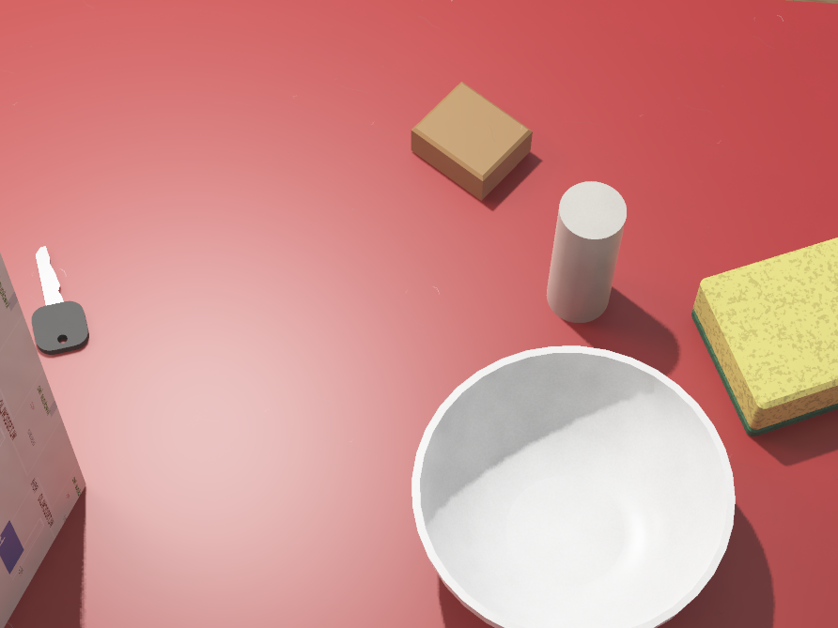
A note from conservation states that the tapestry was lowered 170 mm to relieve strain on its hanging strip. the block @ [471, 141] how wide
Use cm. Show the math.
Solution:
Distance from the camera ≈ 80.3 cm
Edge pixels: (430, 110), (511, 169)
Size in pixels = √((511 - 430)² + (169 - 110)²) = 100 px
Focal length ≈ 1860 px
Actual size = distance from the camera × size in pixels / focal length = 80.3 × 100 / 1860 = 4.3 cm
